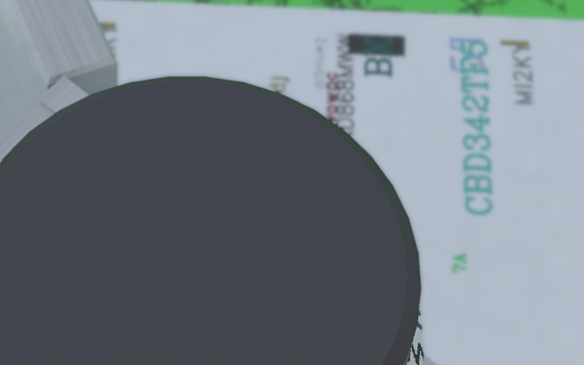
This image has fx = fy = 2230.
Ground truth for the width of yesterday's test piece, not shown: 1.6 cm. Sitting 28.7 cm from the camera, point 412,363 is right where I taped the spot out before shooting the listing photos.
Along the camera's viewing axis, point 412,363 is 28.7 cm out.
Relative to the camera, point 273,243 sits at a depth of 27.3 cm.
